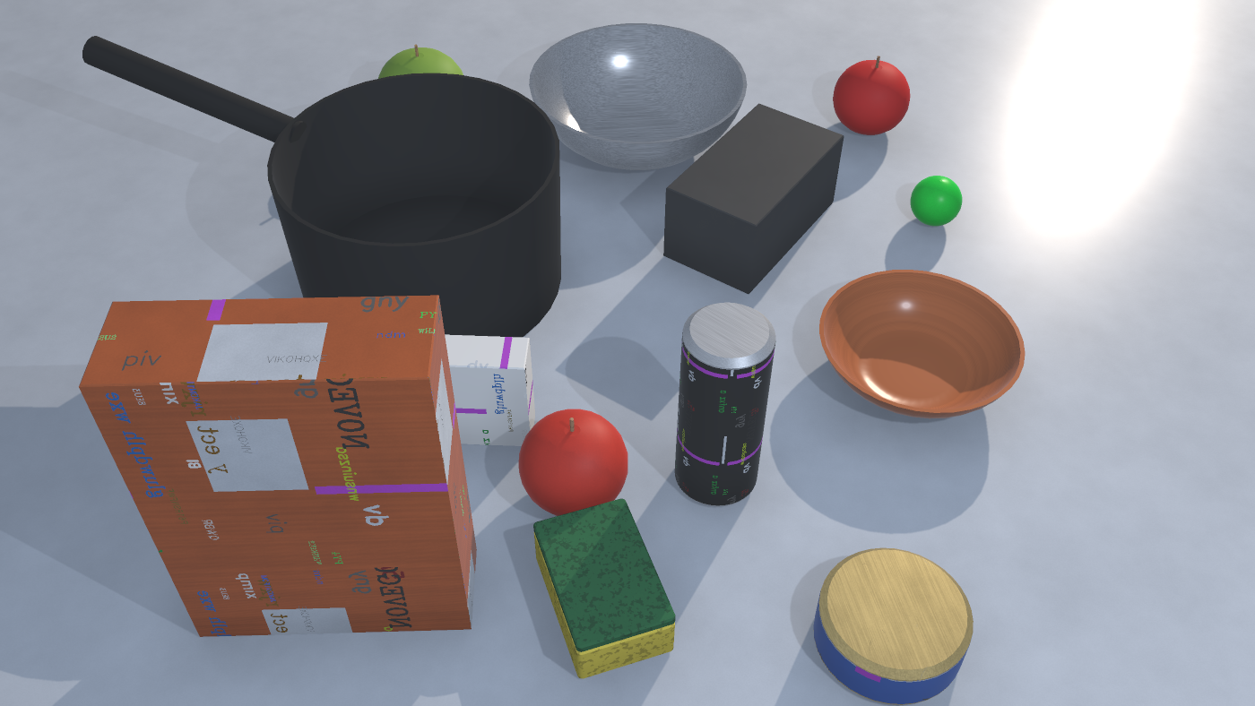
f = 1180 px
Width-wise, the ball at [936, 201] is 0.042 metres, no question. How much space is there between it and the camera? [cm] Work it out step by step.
True size: about 4.2 cm (your figure)
Endpoints: (910, 201), (961, 201)
Apparent size = 961 - 910 = 51 px
Distance from the camera = focal length * true size / apparent size = 1180 * 4.2 / 51 = 97.2 cm
